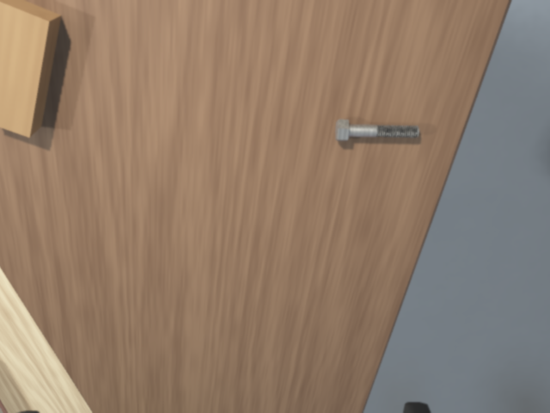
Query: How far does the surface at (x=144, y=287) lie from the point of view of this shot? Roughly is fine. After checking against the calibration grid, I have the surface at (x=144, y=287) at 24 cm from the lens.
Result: 24 cm
